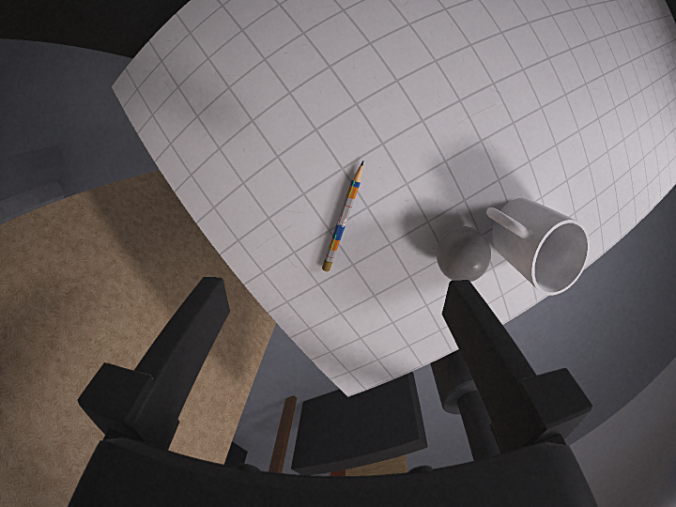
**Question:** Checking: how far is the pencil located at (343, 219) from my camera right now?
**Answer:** around 10.7 inches

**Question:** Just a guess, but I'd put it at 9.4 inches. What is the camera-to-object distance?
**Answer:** around 10.7 inches

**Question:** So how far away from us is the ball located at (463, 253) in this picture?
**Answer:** around 9.2 inches

